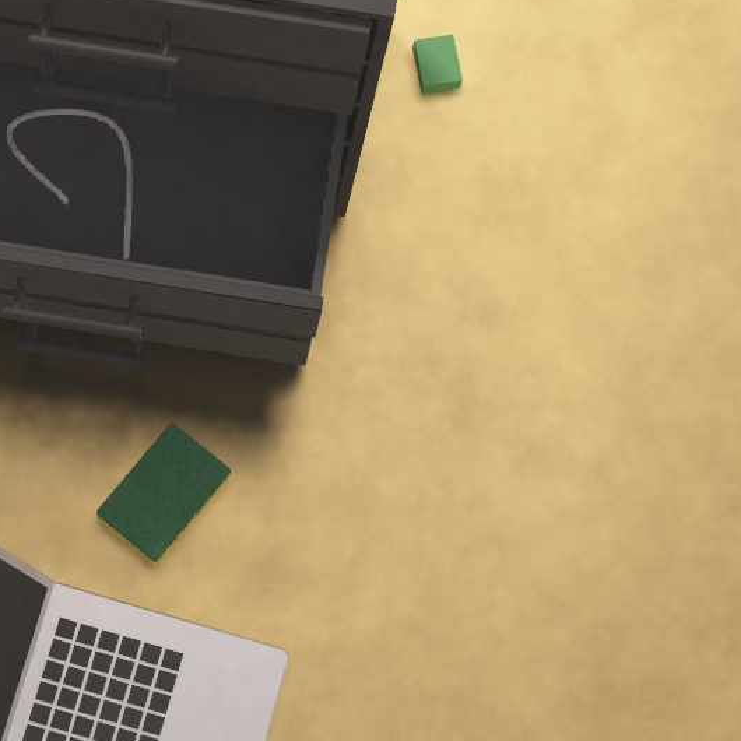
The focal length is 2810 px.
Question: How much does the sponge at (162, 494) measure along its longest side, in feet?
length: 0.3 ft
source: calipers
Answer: 0.3 ft

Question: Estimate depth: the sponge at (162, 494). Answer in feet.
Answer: 7 ft

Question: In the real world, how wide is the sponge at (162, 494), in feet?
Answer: 0.2 ft

